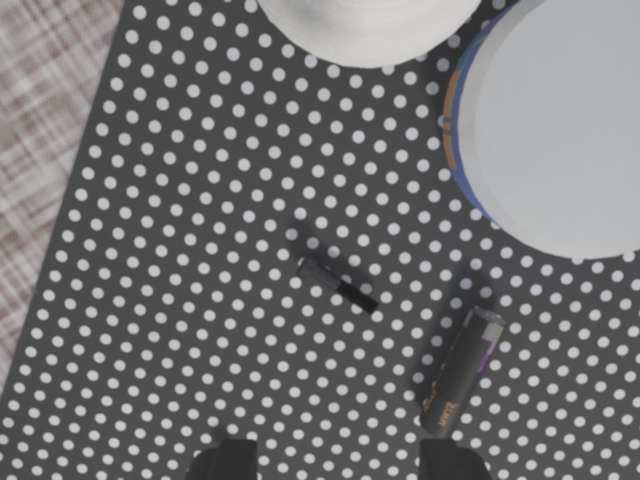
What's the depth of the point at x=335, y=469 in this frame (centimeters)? The point at x=335, y=469 sits about 22 centimeters away.
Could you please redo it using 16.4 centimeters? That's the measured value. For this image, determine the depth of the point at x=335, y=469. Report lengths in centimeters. Based on your figure, 16.4 centimeters.
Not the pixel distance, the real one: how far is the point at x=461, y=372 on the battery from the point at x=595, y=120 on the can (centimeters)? 7.3 centimeters
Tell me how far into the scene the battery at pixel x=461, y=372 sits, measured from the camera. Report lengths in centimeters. 14.4 centimeters from the camera.
